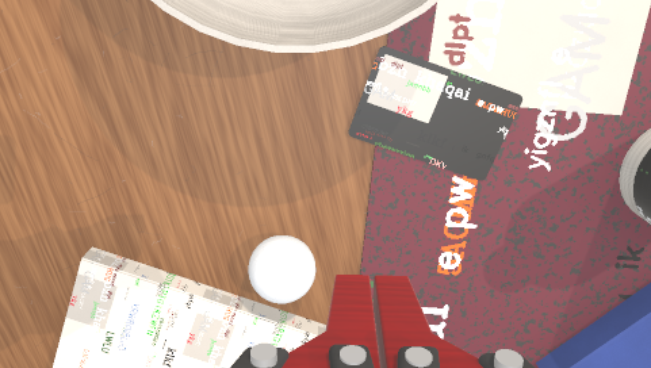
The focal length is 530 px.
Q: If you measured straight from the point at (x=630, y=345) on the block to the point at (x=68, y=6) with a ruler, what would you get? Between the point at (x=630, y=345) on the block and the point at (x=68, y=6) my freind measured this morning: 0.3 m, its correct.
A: It's 0.3 m.
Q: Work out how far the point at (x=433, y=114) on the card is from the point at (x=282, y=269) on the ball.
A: 0.096 m
